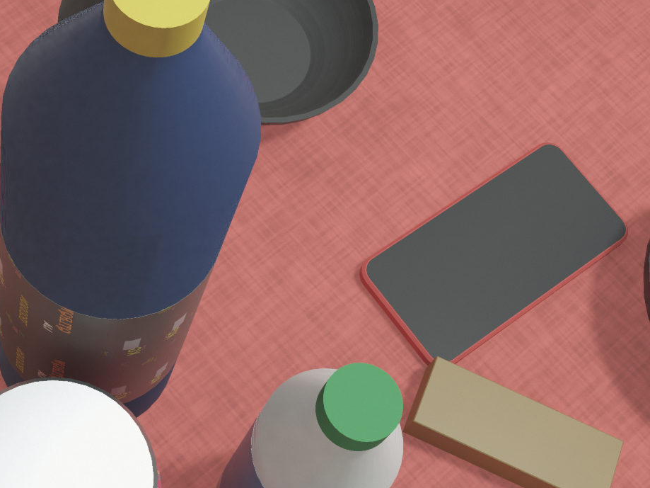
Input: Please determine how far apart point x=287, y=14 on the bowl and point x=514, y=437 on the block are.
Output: It's about 26.4 cm.
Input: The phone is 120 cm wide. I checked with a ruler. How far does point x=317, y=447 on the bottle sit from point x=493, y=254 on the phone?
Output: I get 23.6 cm.
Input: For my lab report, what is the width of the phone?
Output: About 6.9 cm, going by the photo. Is 120 cm a typo?
